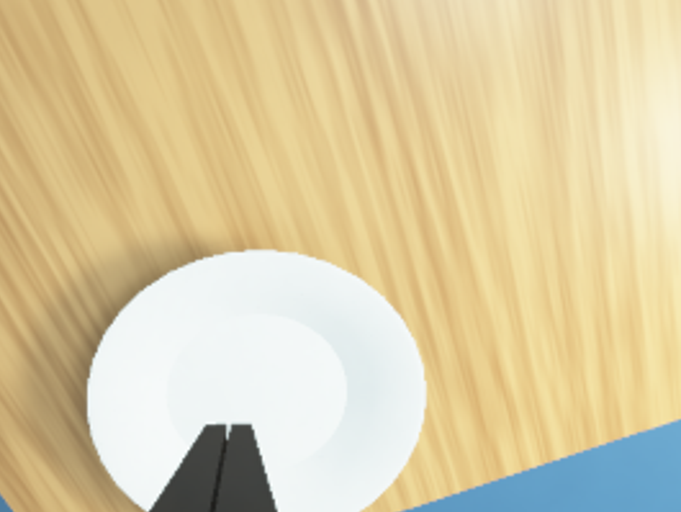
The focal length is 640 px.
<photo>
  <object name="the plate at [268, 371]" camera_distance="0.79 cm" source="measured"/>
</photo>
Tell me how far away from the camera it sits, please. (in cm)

Roughly 30.3 cm. The 0.79 cm figure must have the wrong number or unit.

